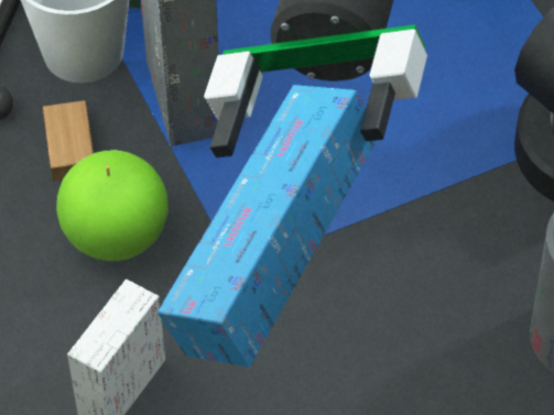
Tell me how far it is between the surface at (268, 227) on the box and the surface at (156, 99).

The distance is about 45 cm.

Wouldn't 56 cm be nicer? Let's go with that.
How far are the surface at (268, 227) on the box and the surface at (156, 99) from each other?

Looks like 45 cm.

